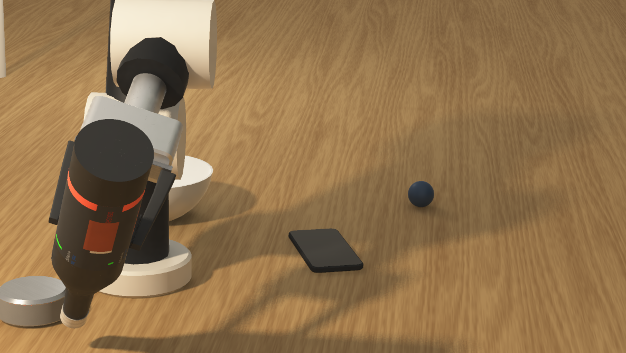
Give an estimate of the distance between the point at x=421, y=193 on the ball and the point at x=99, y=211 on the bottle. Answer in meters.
0.81 m
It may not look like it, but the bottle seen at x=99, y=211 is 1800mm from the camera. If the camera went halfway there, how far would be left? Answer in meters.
0.9 m
